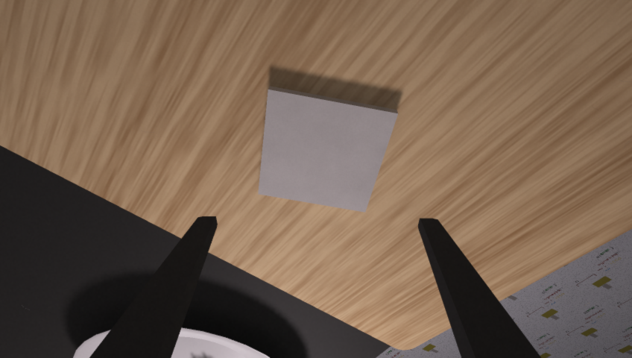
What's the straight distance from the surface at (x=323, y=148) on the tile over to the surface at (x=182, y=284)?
~5.1 inches
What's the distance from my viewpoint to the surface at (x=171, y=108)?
~8.3 inches
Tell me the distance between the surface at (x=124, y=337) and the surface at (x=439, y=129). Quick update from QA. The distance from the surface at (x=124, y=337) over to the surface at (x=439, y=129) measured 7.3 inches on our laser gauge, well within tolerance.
7.3 inches
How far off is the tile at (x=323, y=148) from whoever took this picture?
~8.4 inches
